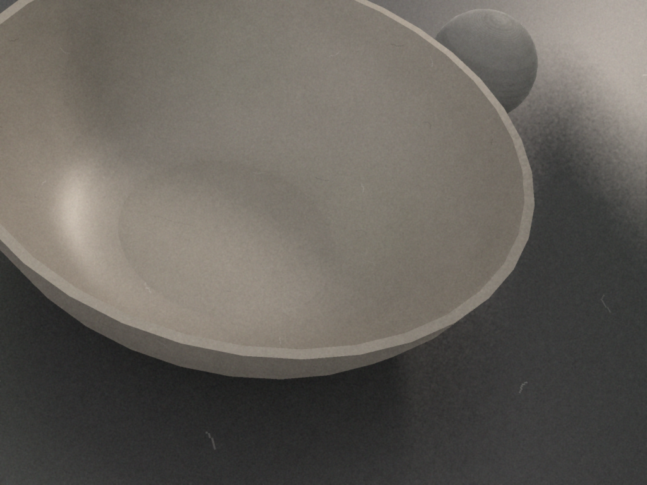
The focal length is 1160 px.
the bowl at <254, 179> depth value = 14.9 in
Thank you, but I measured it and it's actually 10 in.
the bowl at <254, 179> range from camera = 10 in
